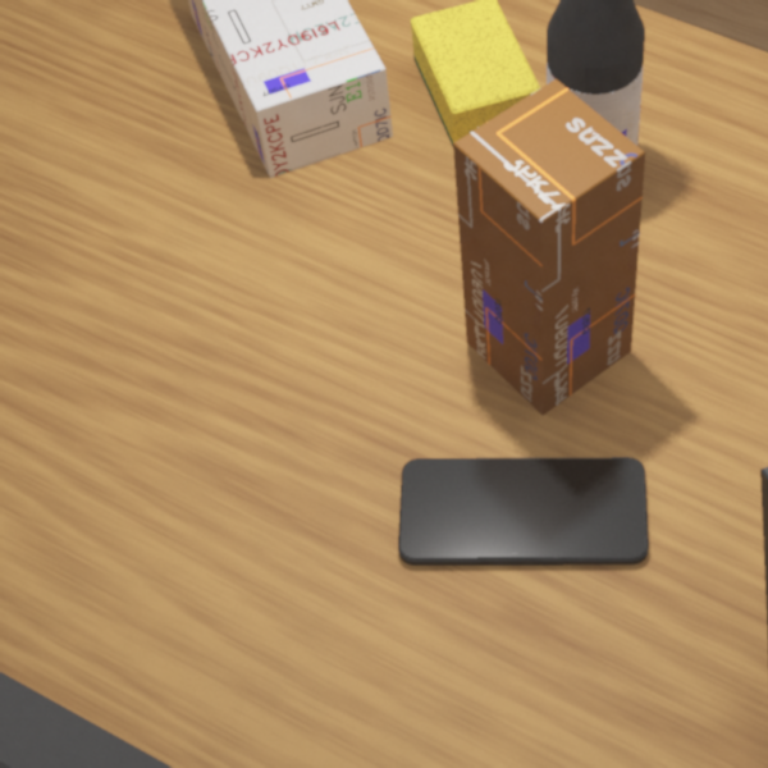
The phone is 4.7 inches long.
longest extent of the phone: 4.7 inches.
